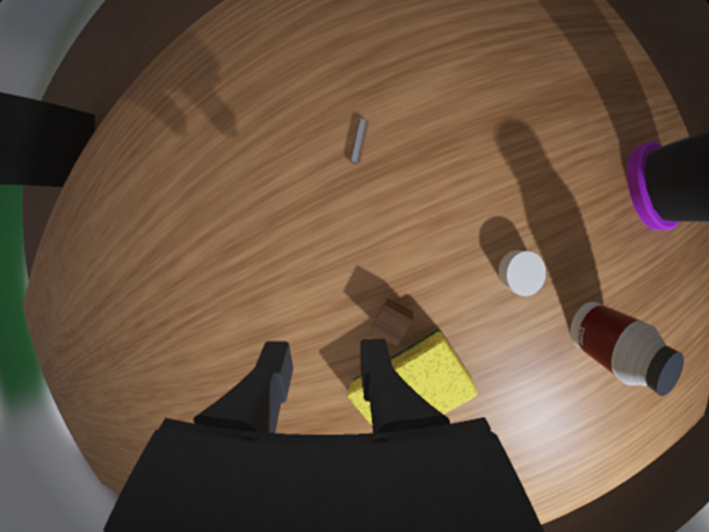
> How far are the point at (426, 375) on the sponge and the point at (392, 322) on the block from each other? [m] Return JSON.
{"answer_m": 0.05}
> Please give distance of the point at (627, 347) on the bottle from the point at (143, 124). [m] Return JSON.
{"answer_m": 0.571}
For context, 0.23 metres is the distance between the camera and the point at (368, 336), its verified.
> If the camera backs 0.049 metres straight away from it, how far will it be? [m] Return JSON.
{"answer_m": 0.279}
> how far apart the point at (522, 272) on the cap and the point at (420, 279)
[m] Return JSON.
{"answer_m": 0.081}
